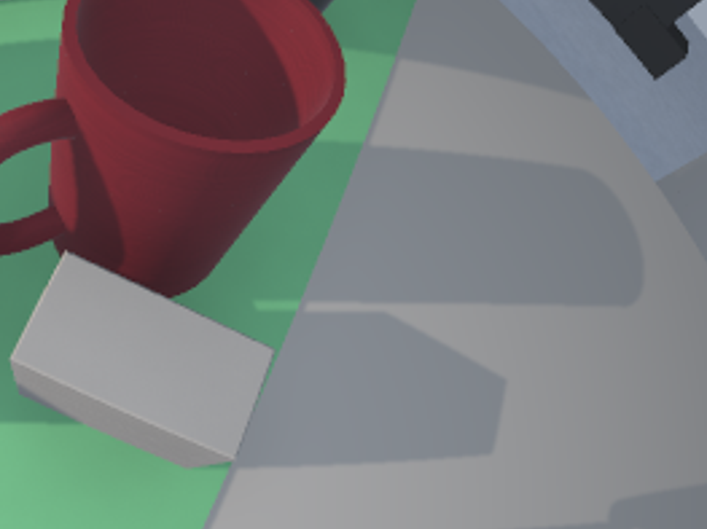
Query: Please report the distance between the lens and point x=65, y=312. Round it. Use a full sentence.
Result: Point x=65, y=312 is at a depth of 0.13 m.
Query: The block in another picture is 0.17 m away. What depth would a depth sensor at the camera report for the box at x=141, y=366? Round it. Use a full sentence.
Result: The camera sees the box at x=141, y=366 at a depth of 0.13 m.
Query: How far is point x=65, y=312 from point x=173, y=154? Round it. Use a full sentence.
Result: The straight-line distance between point x=65, y=312 and point x=173, y=154 is 0.05 m.
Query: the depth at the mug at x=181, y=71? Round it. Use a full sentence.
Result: The depth at the mug at x=181, y=71 is 0.18 m.
